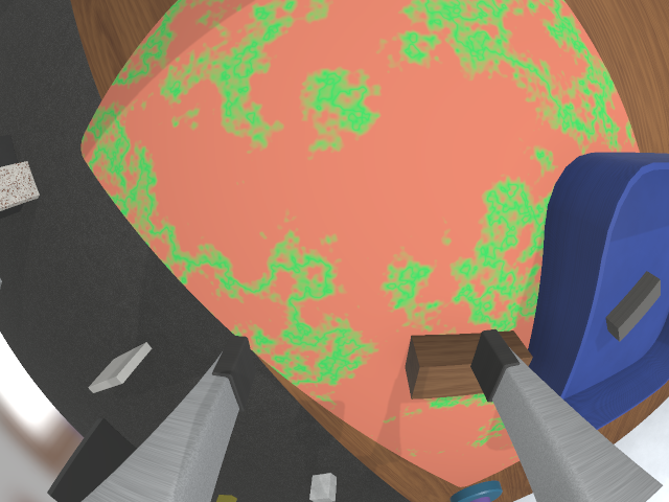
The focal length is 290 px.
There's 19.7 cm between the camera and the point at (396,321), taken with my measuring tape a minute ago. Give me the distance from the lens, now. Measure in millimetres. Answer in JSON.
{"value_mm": 197}
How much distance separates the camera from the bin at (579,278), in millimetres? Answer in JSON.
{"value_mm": 130}
